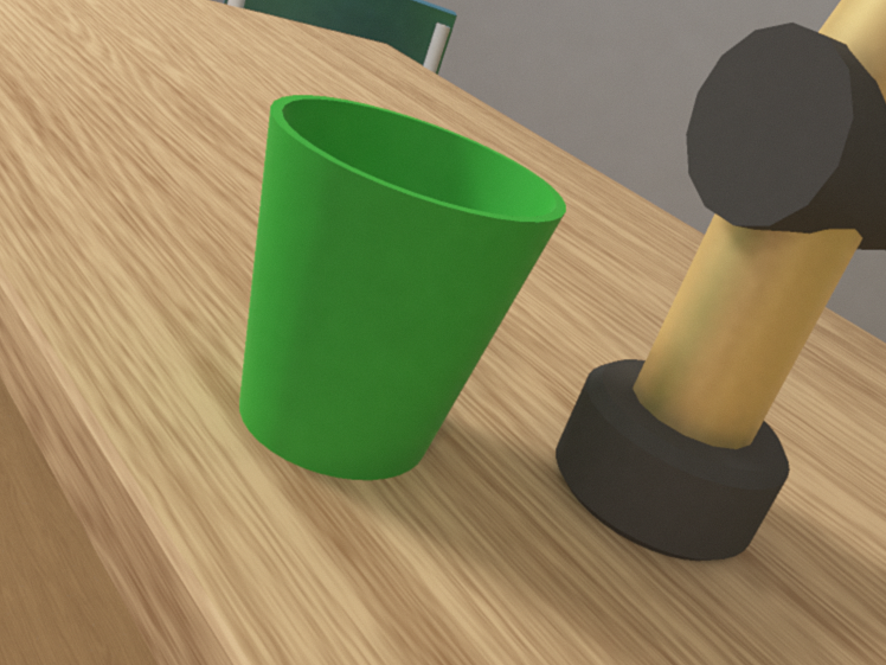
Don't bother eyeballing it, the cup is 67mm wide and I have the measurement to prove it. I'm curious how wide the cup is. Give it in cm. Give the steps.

Real size = 6.7 cm, as given
So the width is 6.7 cm.
